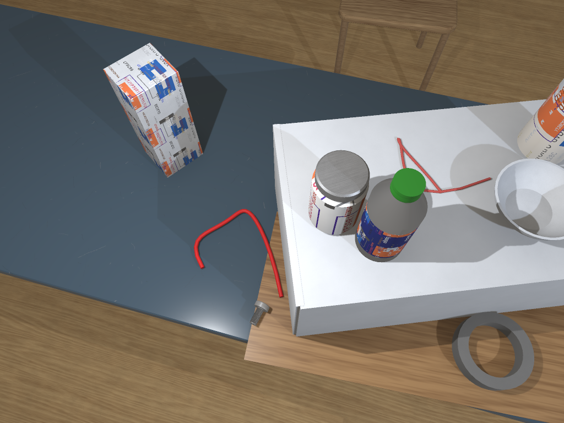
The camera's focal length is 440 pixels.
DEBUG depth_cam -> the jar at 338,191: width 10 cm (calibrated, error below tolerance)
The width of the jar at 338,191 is 10 cm.
